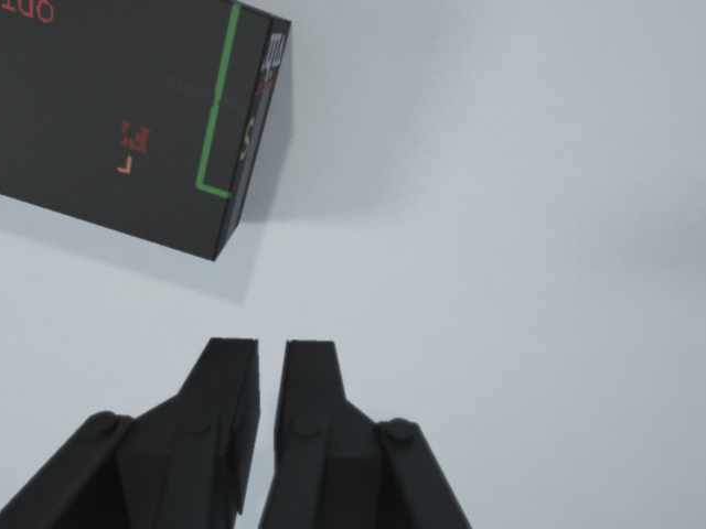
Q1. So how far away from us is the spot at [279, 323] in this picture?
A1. 18.3 cm

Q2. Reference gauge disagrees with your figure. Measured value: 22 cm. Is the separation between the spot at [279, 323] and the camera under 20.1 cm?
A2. no

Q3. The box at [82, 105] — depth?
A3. 13.9 cm

